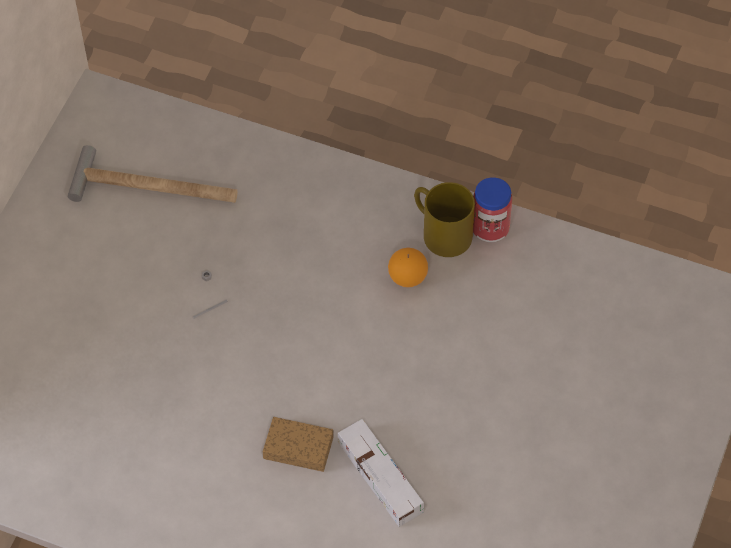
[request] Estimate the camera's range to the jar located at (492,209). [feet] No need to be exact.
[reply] roughly 12 ft
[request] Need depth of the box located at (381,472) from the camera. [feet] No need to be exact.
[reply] roughly 11 ft
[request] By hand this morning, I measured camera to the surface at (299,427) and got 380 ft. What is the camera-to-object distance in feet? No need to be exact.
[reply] Roughly 11 ft. The 380 ft figure must have the wrong number or unit.
